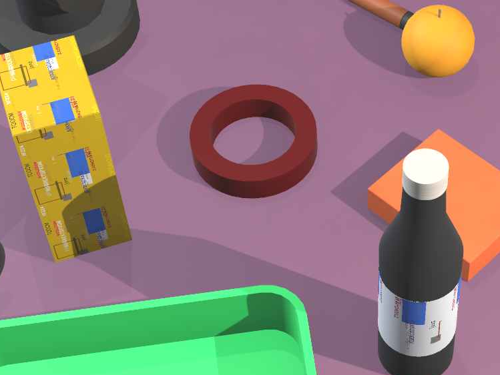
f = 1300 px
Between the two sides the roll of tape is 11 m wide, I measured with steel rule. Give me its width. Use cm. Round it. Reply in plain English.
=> That 11 m doesn't fit this picture. I'd estimate 11cm.
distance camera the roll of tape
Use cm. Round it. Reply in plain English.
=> Around 111cm.
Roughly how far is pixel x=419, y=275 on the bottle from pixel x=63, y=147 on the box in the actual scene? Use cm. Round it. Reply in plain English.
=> Approximately 29cm.
